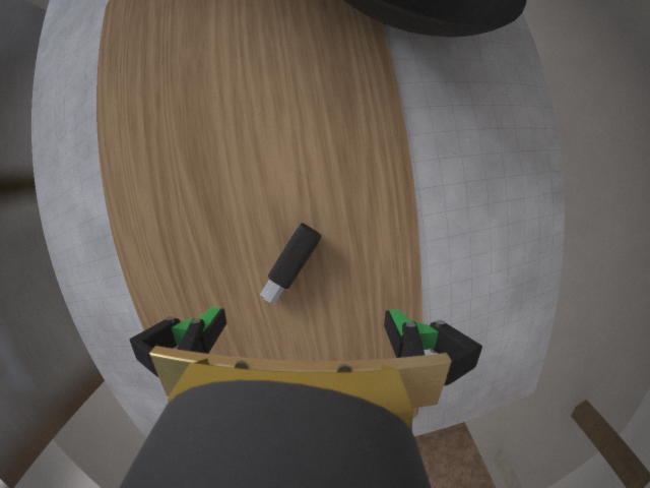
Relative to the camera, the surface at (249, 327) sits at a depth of 7.5 inches.
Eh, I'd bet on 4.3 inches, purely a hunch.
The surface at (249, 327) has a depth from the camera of 7.5 inches.
